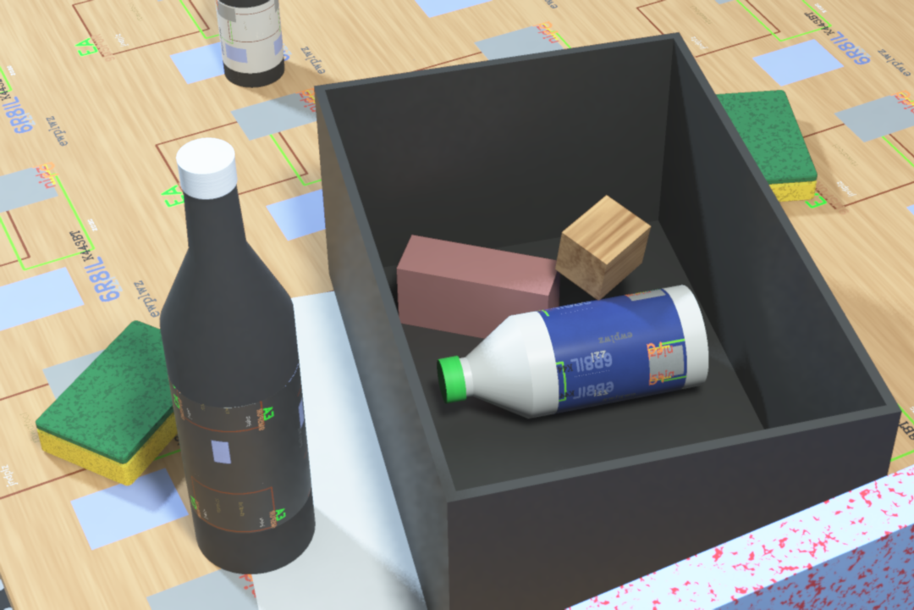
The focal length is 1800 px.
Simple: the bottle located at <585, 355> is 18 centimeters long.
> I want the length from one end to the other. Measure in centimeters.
18 cm
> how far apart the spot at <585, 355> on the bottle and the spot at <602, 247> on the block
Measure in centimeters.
~7.3 cm
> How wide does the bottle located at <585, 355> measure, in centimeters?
~6.8 cm
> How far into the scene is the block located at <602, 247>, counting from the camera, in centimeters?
~119.4 cm
